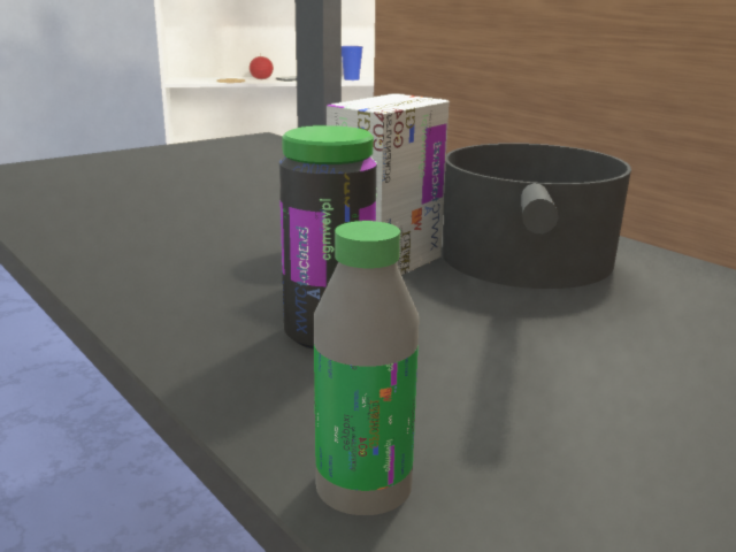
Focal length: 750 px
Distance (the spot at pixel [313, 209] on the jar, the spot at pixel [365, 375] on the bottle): 7.1 inches.
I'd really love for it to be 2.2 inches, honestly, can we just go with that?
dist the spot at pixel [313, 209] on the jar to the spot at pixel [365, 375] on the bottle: 7.1 inches.
